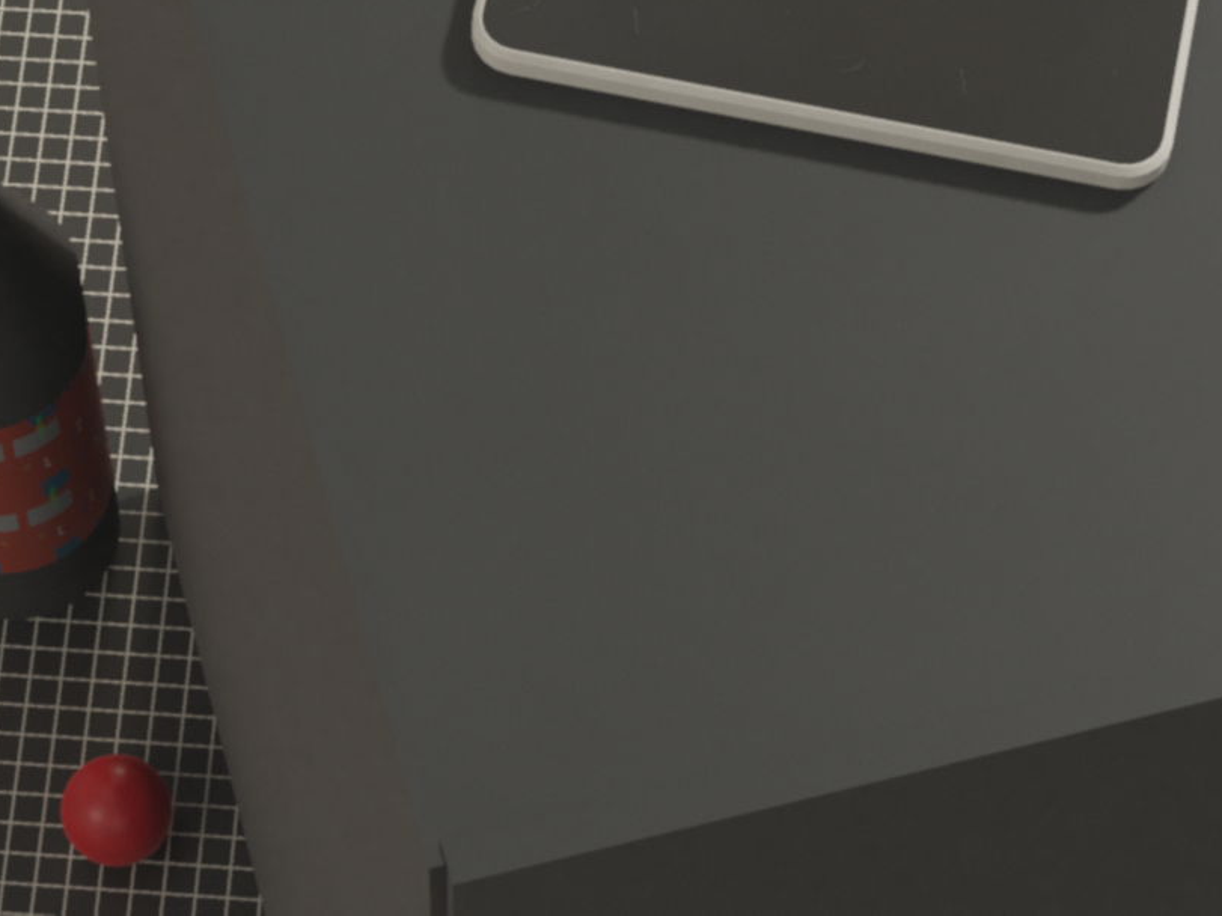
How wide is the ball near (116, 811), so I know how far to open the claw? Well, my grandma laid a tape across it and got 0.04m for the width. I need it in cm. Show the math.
Physical size = 4.0 cm (your figure)
No estimate is needed, so the answer is 4.0 cm.
